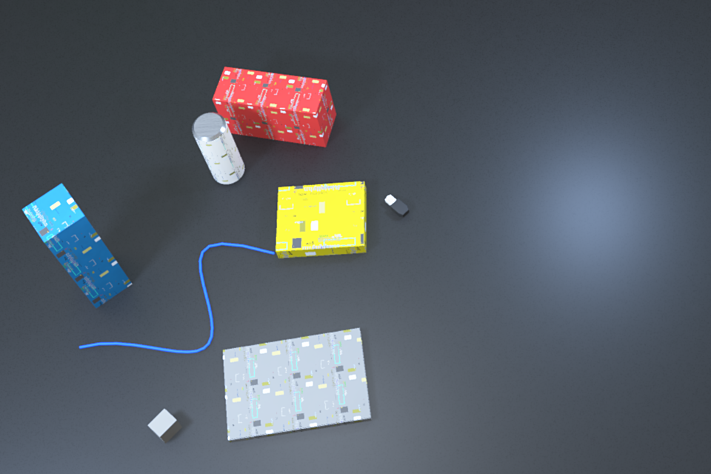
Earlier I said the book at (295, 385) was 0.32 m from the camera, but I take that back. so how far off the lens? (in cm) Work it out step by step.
True size ≈ 20.5 cm
Edge pixels: (226, 396), (365, 374)
Apparent size = sqrt((365 - 226)^2 + (396 - 374)^2) = 141 px
Focal length ≈ 1170 px
Distance from the camera = focal length * true size / apparent size = 1170 * 20.5 / 141 = 170.1 cm
